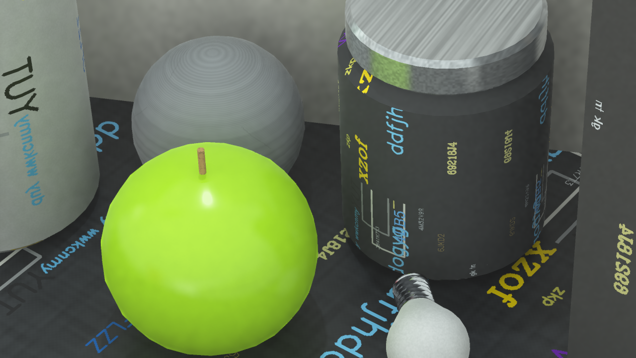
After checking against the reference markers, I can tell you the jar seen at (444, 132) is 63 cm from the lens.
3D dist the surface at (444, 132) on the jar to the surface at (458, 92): 1.5 cm
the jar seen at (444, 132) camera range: 63 cm
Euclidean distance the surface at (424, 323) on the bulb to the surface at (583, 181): 7.3 cm
